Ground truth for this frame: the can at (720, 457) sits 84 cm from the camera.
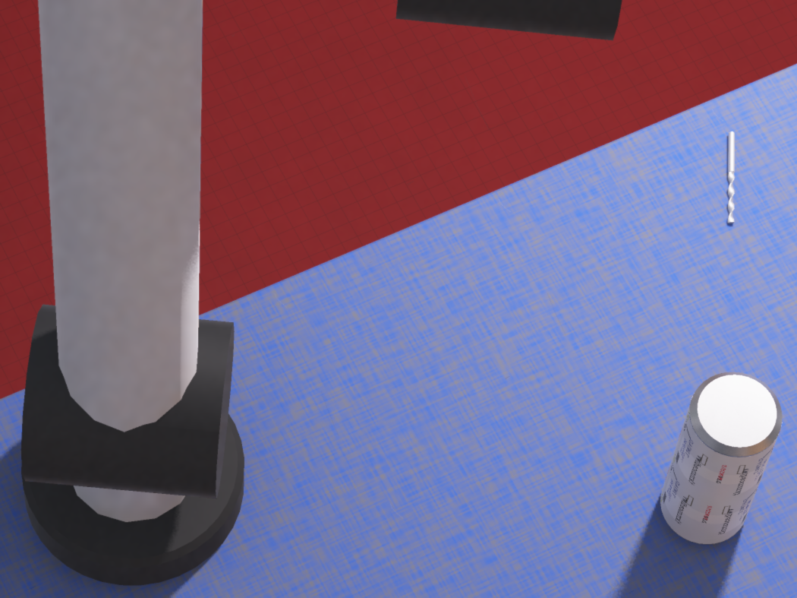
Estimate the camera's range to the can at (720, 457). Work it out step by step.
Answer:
Distance: about 84.0 cm (given)
So the depth is 84.0 cm.
